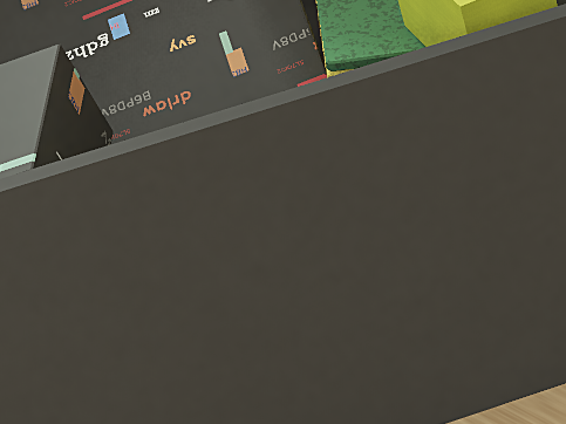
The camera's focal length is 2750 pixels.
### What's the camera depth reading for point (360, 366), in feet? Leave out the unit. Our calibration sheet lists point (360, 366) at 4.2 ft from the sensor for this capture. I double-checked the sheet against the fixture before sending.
4.2

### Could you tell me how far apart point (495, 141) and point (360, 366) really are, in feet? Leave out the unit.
0.4

